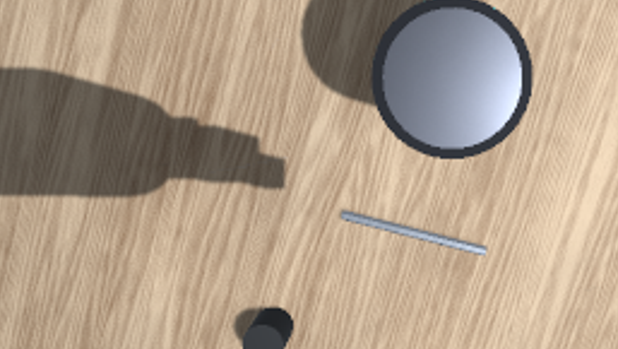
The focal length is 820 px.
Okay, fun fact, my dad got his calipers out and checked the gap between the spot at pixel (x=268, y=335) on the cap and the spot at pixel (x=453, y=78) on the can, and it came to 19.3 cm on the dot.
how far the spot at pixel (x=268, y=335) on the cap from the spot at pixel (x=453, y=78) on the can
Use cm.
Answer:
19.3 cm
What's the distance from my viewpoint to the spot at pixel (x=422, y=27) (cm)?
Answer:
roughly 27.7 cm
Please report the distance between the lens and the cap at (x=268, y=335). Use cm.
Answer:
roughly 41.7 cm
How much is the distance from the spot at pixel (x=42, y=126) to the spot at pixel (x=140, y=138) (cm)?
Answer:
roughly 5.1 cm
